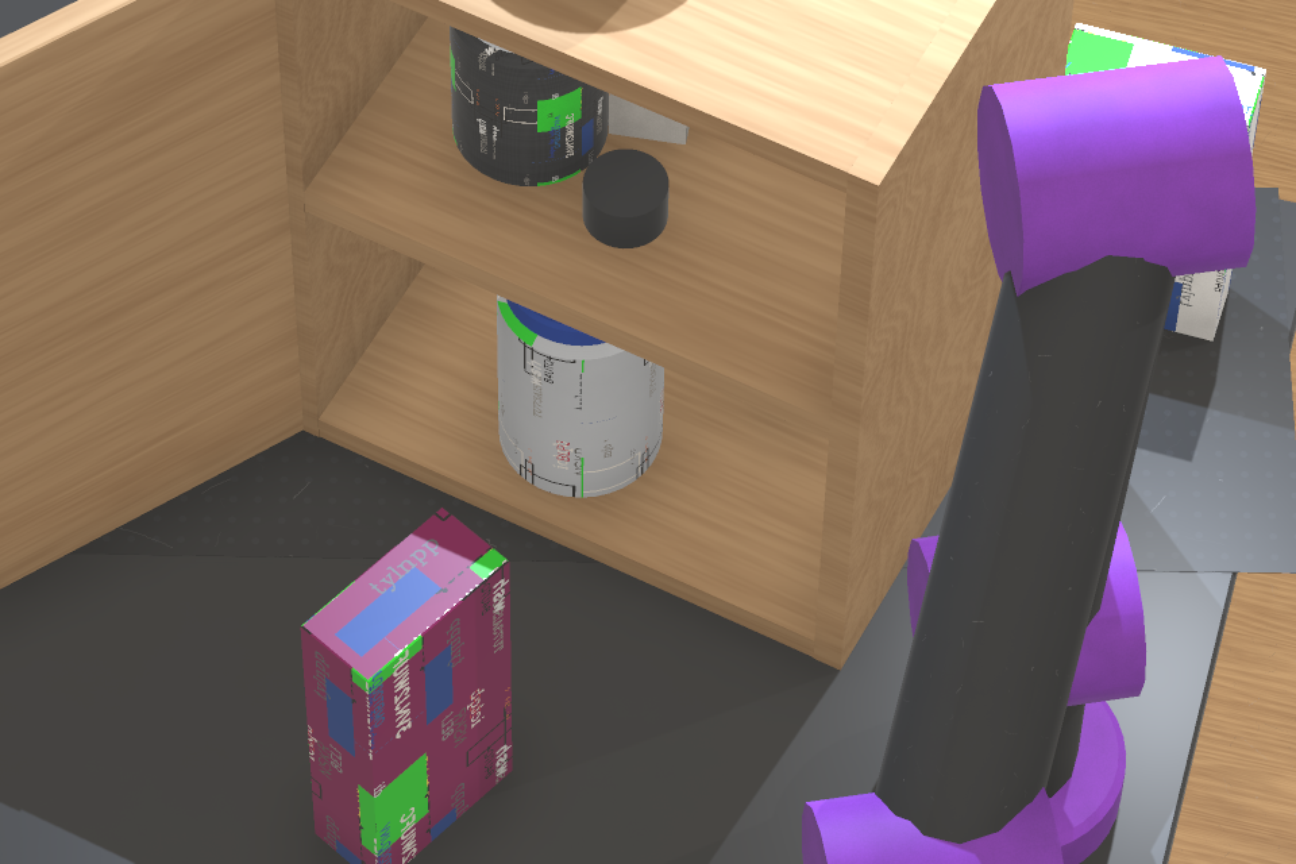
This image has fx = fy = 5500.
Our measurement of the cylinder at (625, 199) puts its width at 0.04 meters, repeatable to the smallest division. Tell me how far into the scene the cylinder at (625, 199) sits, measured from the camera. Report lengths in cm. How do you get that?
Actual span = 4.0 cm (from the question)
Endpoints: (583, 198), (667, 198)
Apparent span = 667 − 583 = 84 px
Distance = focal length × actual span ÷ apparent span = 5500 × 4.0 ÷ 84 = 261.9 cm
